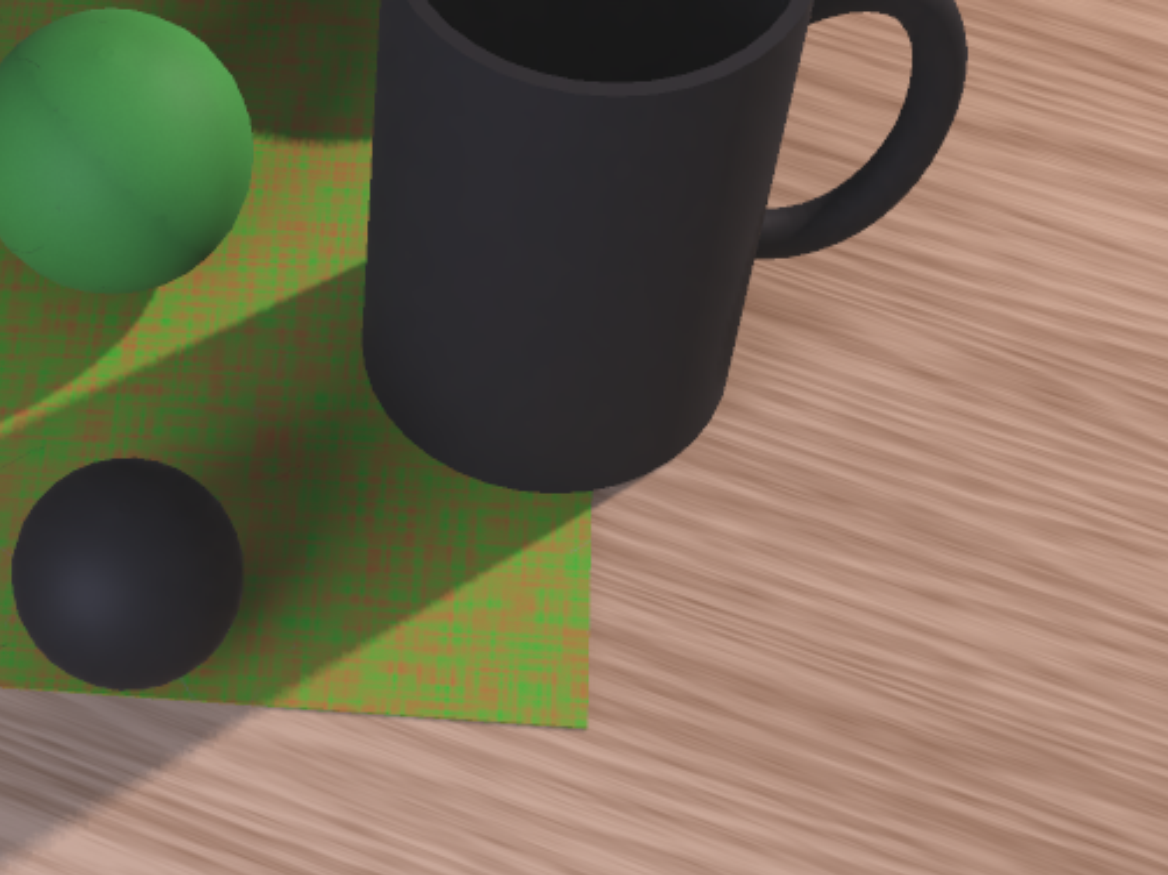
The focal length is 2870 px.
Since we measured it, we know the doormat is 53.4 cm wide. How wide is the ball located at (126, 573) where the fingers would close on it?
approx. 4.1 cm
